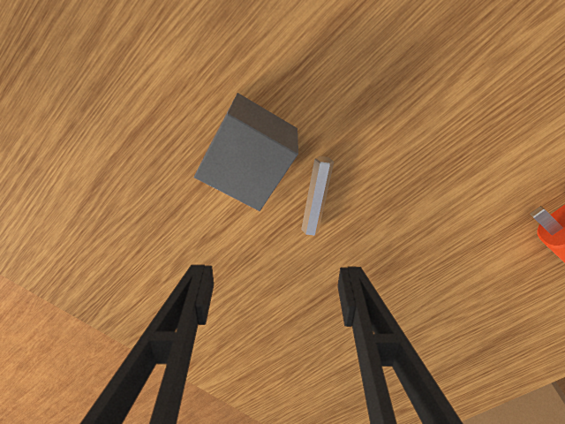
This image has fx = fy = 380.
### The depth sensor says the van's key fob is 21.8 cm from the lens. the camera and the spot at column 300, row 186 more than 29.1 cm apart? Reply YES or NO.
NO

